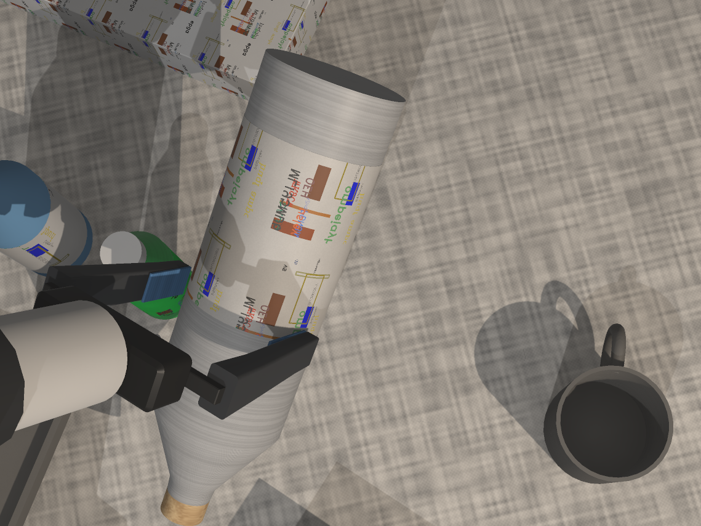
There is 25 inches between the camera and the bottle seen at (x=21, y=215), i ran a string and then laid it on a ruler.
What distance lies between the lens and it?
25 inches
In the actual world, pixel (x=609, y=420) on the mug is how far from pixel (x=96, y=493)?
Roughly 13.9 inches
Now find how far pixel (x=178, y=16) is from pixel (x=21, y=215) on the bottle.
Roughly 7.6 inches
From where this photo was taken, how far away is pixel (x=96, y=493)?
Roughly 27.6 inches
